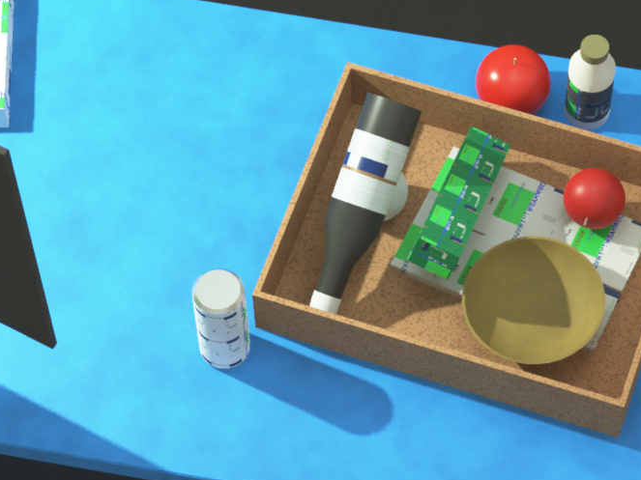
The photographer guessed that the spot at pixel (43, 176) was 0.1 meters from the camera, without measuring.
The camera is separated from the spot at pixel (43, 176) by 2.9 meters.
